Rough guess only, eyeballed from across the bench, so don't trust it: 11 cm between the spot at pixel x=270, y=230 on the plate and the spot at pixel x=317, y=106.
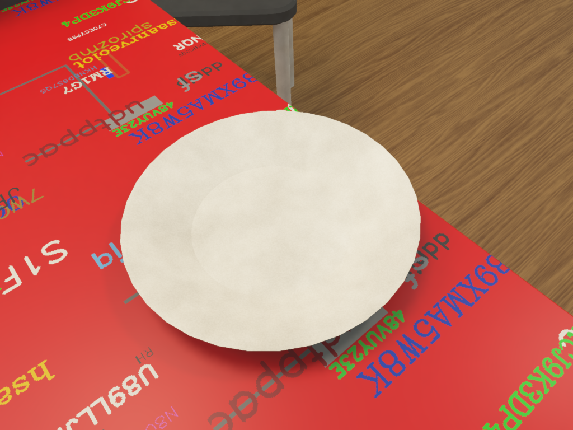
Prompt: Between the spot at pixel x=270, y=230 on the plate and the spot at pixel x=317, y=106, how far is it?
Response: 110.8 cm

